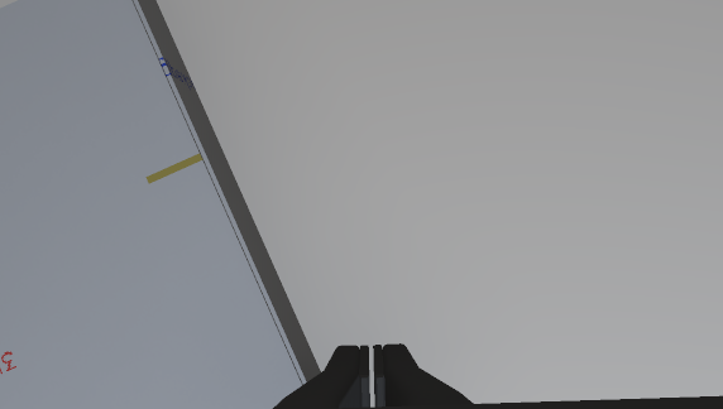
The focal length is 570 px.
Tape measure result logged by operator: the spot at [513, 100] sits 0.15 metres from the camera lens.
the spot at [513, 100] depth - 0.15 metres
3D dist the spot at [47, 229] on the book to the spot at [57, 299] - 0.016 metres
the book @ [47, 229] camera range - 0.133 metres
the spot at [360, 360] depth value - 0.126 metres
